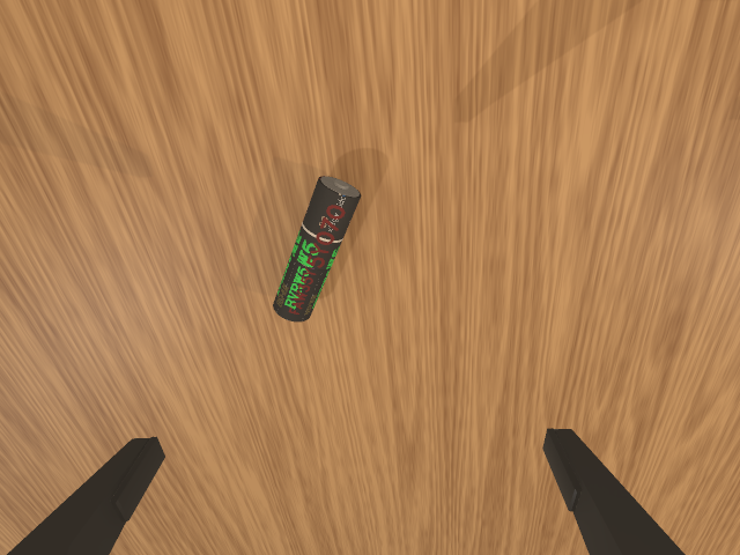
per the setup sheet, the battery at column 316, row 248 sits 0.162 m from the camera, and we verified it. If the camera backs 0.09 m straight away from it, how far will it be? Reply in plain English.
That comes to 0.252 m.
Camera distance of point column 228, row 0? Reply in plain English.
The depth is 0.138 m.
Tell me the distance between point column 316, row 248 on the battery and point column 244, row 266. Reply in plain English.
I get 0.046 m.
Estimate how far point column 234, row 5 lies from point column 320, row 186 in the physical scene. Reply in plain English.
It comes to 0.067 m.
